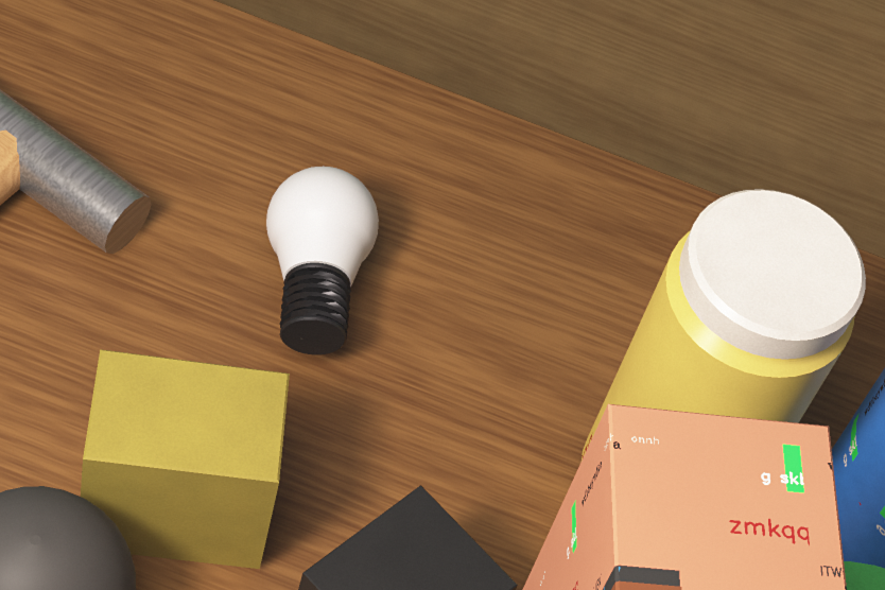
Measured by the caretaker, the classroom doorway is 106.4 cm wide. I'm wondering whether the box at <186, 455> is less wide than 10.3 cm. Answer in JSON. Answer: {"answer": true}
